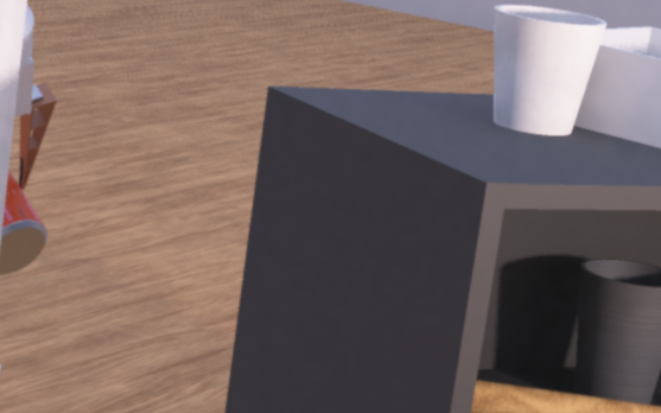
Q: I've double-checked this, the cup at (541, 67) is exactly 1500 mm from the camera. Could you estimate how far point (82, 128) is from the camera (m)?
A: 3.52
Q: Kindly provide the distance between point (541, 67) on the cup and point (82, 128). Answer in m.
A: 2.09
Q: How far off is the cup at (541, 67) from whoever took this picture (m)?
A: 1.5
